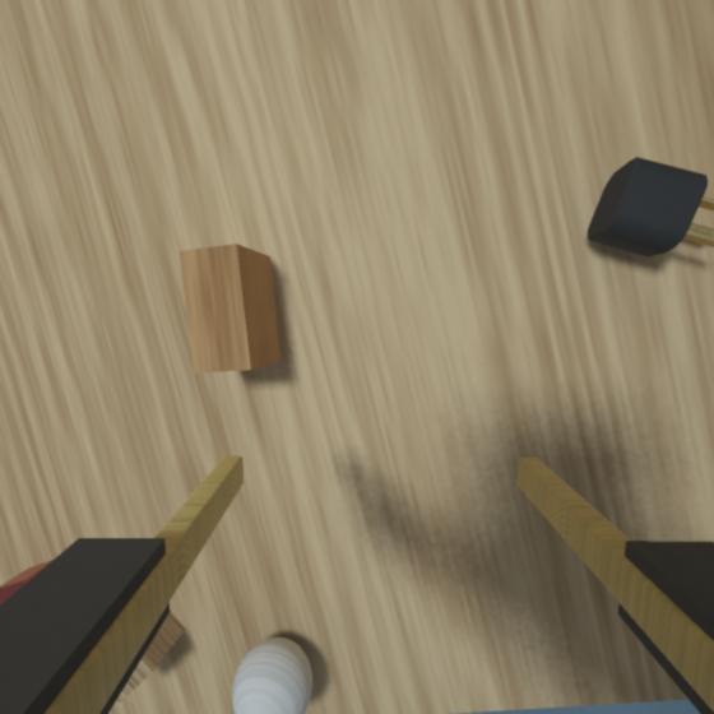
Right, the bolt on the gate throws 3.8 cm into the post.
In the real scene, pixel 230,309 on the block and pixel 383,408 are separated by 8.7 cm, point to point.
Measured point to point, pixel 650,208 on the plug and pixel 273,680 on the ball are 25.9 cm apart.
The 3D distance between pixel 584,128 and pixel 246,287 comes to 16.1 cm.
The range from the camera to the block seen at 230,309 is 16.7 cm.
